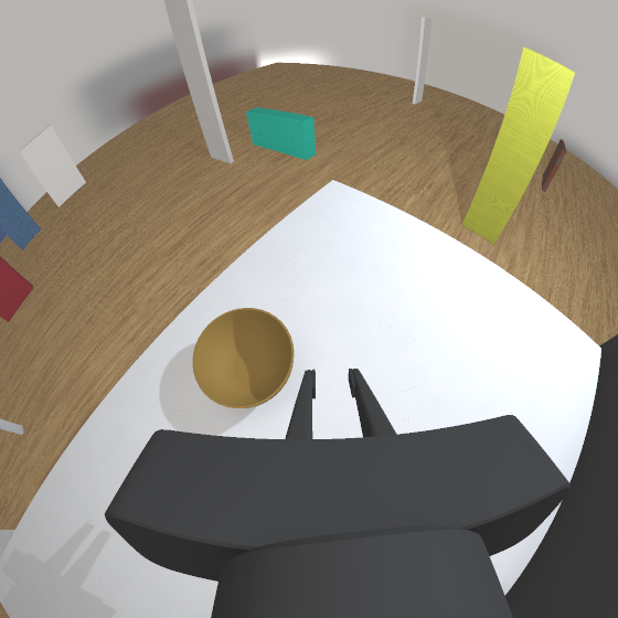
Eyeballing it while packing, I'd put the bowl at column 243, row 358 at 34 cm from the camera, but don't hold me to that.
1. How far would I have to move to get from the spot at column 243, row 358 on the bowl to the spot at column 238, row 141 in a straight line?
About 226.6 cm.
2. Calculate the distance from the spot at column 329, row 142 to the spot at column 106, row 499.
Somewhere around 232.3 cm.
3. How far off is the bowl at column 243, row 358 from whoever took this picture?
40.8 cm or so.
